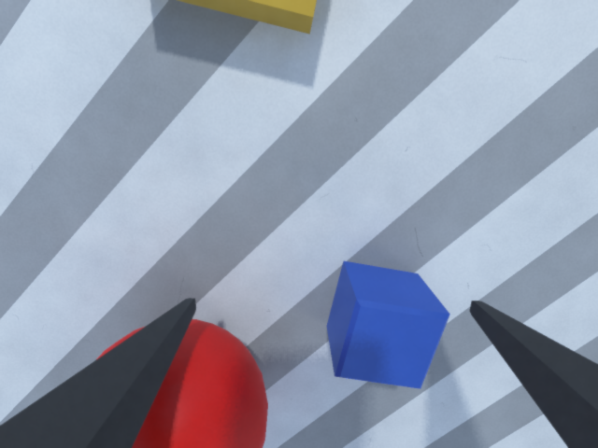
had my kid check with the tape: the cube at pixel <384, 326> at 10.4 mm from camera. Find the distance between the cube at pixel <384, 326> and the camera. It looks closer to 10.4 cm, so I'd double-check that 10.4 mm.
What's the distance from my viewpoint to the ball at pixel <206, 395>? 9.2 cm.
